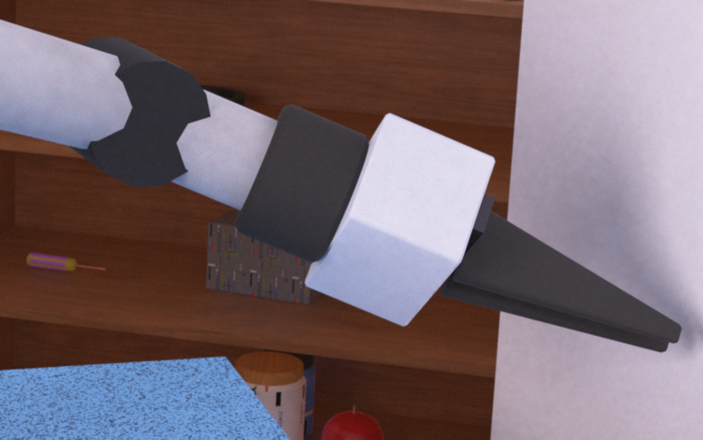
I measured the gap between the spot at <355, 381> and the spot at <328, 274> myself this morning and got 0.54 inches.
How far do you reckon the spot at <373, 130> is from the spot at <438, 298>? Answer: 8.2 inches
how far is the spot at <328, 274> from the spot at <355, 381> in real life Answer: 0.54 inches can't be right. It looks like about 53.5 inches.
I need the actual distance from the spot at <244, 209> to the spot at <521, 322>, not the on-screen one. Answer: 12.8 inches
